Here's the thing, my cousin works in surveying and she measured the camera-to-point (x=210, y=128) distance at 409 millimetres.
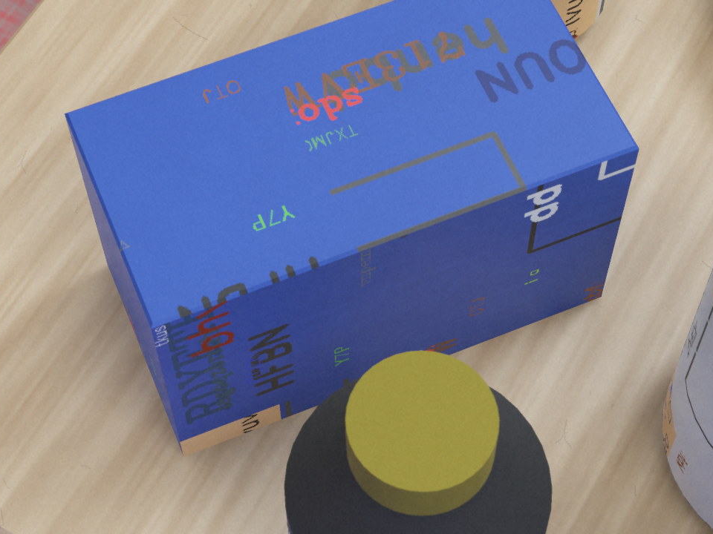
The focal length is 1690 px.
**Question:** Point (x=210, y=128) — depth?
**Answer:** 409 millimetres

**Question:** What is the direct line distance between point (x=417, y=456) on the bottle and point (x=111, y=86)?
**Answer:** 223 millimetres

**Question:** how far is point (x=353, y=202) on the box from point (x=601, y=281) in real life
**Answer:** 96 millimetres

